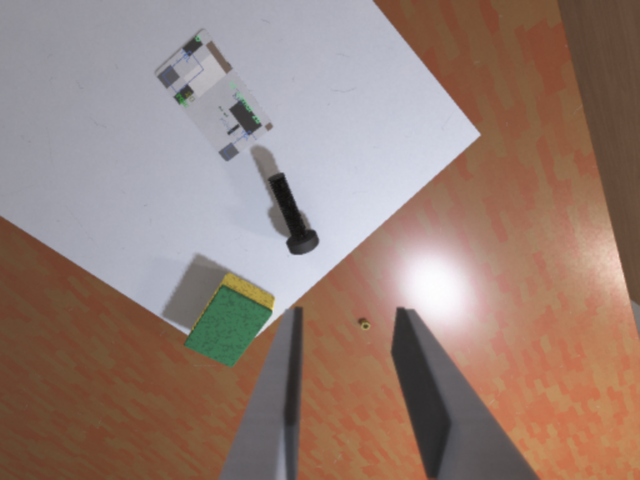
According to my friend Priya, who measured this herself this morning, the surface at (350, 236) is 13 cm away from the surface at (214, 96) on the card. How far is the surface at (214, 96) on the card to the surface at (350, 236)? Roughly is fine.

13 cm

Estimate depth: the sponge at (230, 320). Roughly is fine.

25 cm

